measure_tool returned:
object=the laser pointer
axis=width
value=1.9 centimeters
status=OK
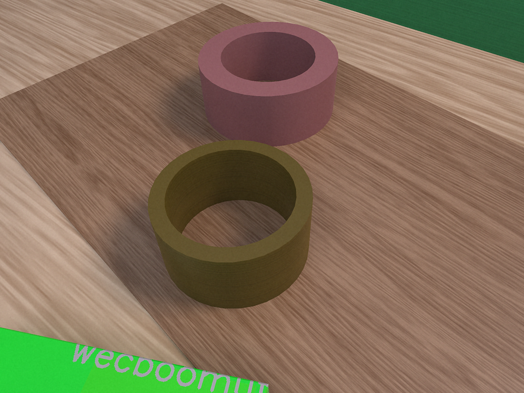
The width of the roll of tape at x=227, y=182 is 9 centimeters.
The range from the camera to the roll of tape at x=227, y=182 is 31 centimeters.
